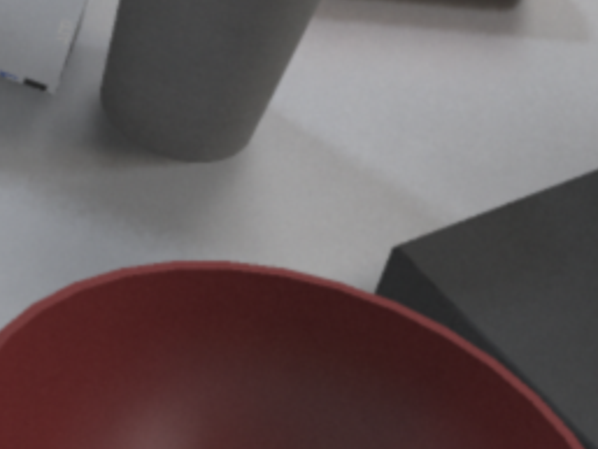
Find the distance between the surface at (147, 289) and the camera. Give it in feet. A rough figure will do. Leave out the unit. 4
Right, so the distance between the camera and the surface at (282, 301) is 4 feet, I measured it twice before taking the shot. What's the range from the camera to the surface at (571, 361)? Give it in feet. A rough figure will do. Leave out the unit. 4
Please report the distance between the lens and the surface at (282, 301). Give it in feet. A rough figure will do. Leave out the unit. 4
